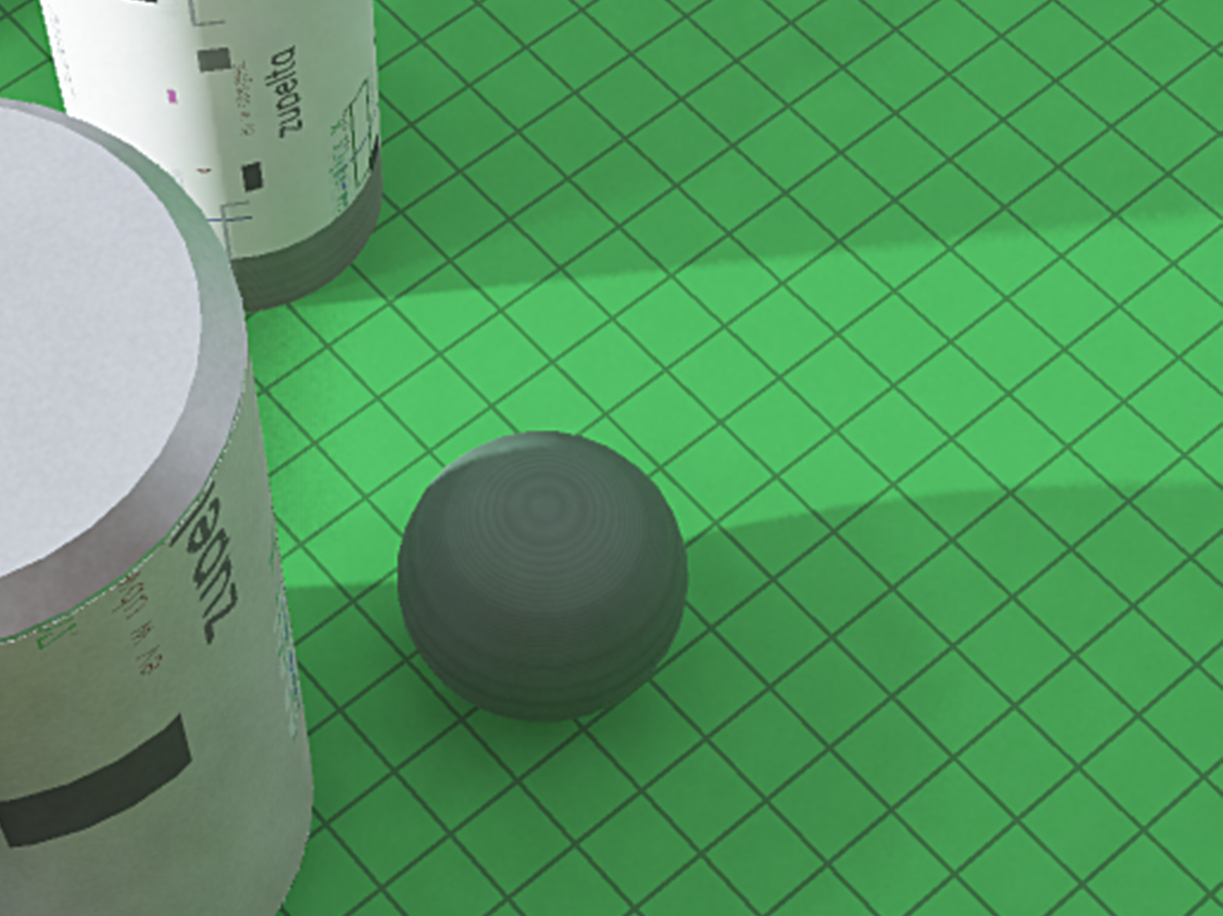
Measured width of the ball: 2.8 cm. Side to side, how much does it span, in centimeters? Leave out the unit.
2.8
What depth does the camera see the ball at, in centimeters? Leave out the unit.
24.4
